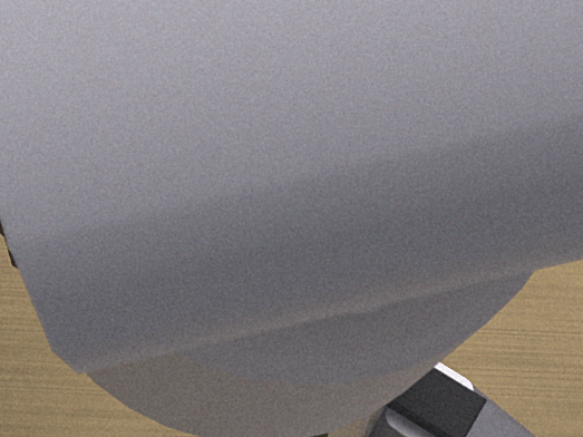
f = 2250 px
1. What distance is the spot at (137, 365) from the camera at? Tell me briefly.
The spot at (137, 365) sits about 30.5cm away.
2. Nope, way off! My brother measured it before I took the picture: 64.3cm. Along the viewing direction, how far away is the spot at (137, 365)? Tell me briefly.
Using the given value, 64.3cm.
